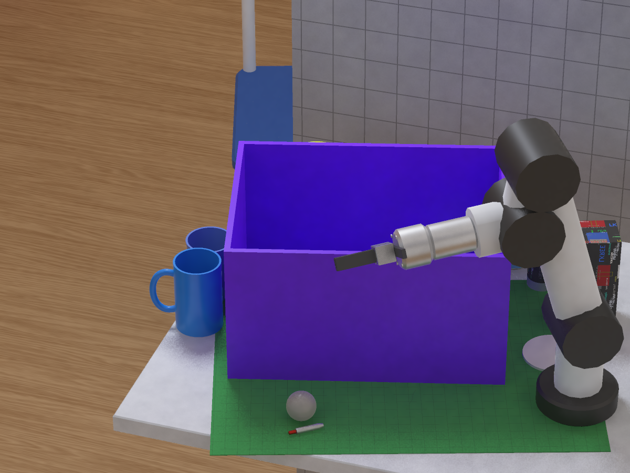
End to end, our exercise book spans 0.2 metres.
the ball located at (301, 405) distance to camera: 3.22 metres
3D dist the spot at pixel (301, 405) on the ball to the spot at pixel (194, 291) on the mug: 0.27 metres
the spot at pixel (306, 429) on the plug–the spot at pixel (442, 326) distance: 0.24 metres
